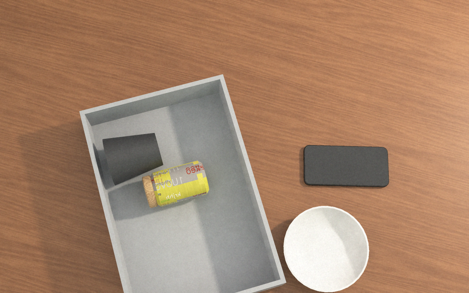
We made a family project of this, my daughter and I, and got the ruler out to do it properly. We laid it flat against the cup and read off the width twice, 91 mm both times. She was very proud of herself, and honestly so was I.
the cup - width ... 91 mm
